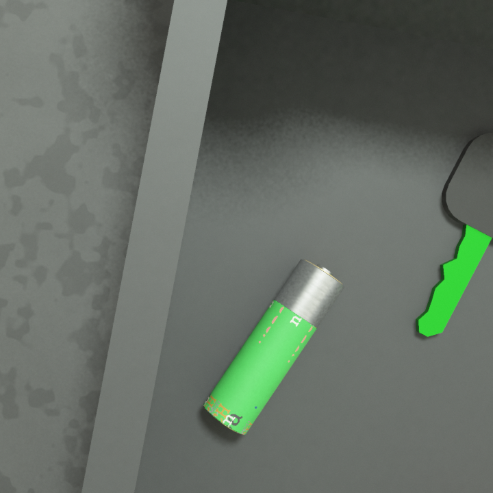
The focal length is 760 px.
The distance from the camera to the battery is 0.207 metres.
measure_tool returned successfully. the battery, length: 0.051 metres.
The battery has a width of 0.014 metres.
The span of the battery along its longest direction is 0.051 metres.
